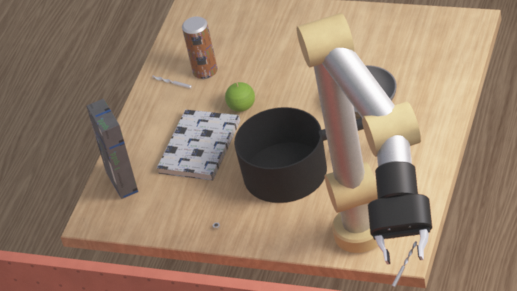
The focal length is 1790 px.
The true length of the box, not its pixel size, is 0.2 m.
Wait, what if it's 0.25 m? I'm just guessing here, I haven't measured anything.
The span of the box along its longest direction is 0.2 m.
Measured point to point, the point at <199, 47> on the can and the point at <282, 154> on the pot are 0.31 m apart.
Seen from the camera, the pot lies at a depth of 3.53 m.
